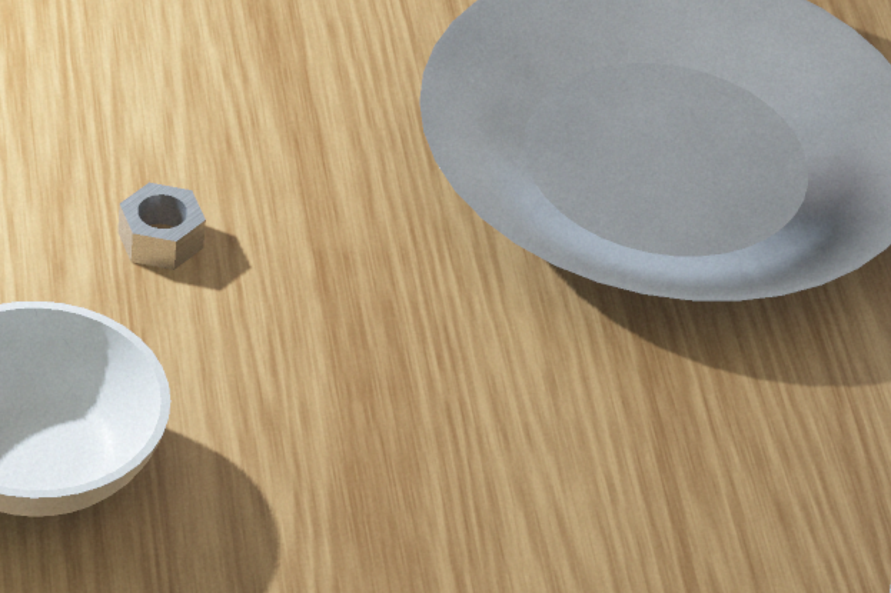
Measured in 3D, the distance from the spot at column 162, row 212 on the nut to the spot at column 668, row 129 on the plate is 7.4 inches.
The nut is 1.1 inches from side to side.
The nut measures 1.1 inches across.
